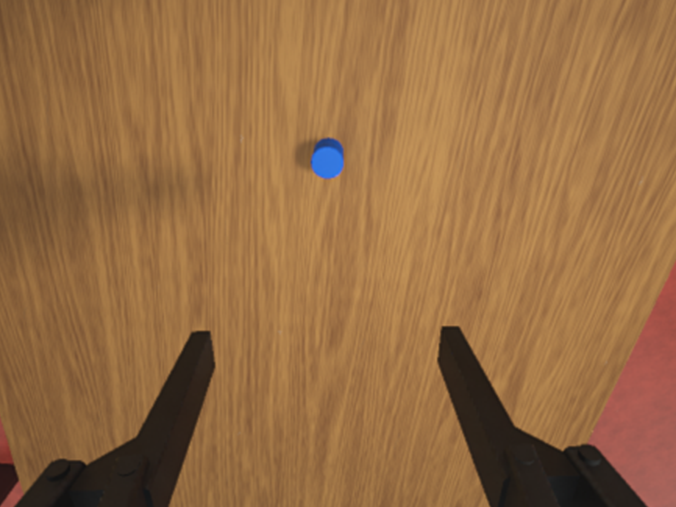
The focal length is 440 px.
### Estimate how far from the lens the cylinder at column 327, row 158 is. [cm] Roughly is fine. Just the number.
38

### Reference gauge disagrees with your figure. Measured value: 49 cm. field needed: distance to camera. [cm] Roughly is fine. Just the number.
49

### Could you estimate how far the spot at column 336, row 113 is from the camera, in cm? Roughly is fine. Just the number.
51

